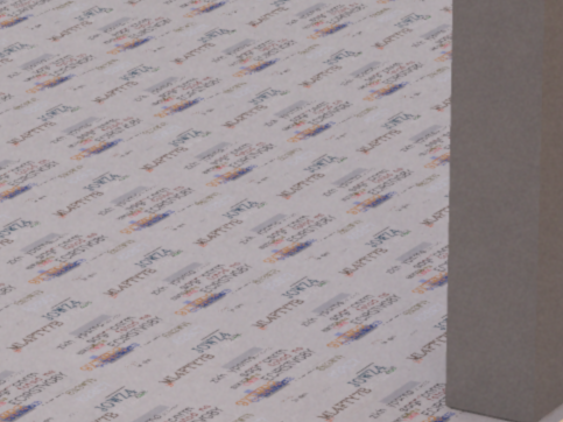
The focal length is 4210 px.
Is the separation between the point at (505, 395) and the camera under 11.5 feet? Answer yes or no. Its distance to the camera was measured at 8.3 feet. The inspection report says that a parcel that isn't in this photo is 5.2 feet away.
yes
